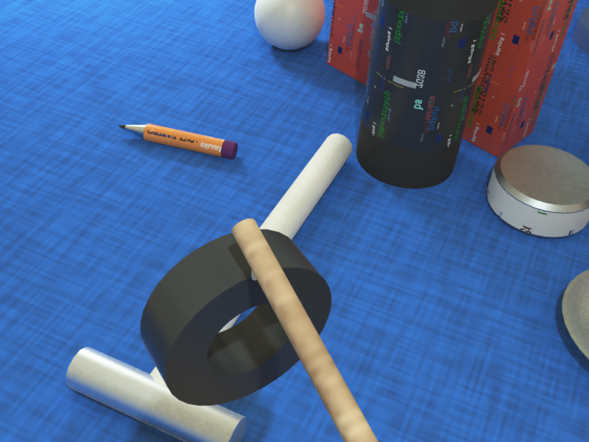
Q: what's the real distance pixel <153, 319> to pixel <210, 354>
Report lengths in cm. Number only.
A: 3
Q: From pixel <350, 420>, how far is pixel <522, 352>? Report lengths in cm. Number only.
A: 36.1
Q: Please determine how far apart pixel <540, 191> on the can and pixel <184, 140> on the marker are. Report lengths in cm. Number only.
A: 29.7
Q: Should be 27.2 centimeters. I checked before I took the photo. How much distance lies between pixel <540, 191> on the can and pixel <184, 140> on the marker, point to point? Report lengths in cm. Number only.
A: 27.2
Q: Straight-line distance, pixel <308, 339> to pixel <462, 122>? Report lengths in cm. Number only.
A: 41.2
